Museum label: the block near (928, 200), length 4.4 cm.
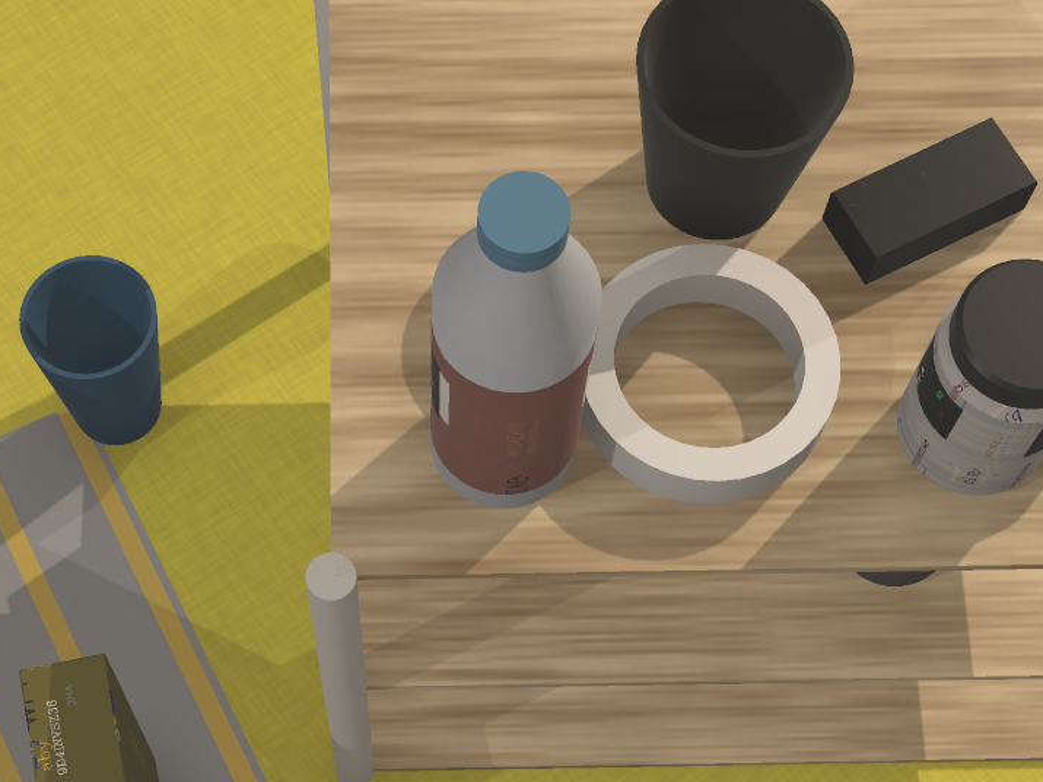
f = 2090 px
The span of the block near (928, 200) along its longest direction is 4.4 cm.
